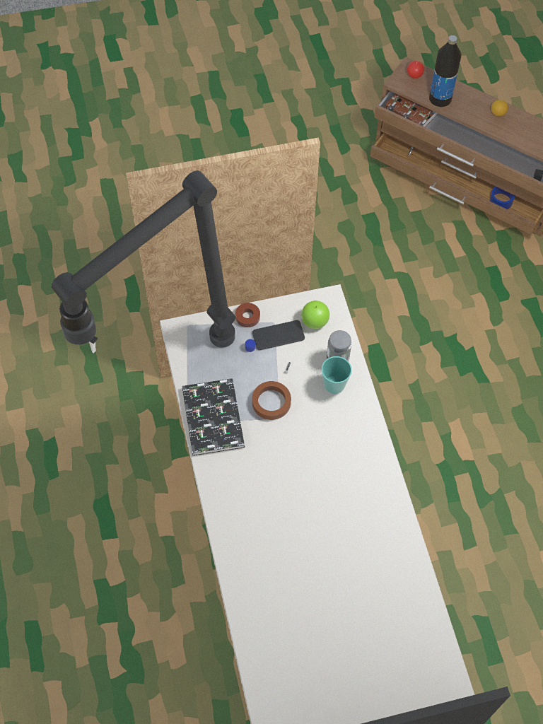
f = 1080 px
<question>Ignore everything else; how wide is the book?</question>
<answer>0.5ft</answer>
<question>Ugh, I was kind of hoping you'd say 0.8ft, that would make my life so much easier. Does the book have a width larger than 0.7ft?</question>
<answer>no</answer>
